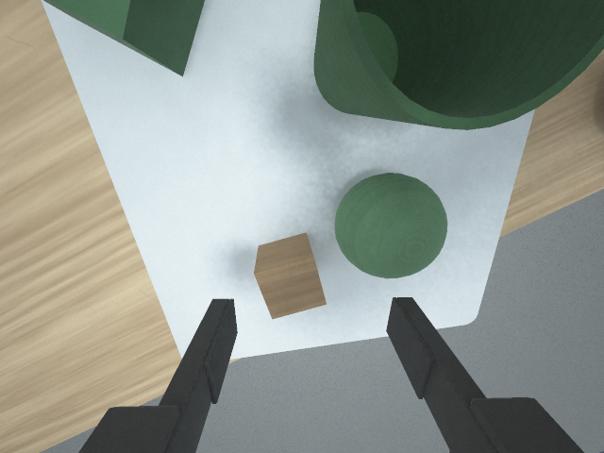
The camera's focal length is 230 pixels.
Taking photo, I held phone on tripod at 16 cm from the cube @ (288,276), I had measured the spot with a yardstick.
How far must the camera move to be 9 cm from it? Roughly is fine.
7 cm.

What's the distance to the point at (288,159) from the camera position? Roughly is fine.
Approx. 17 cm.

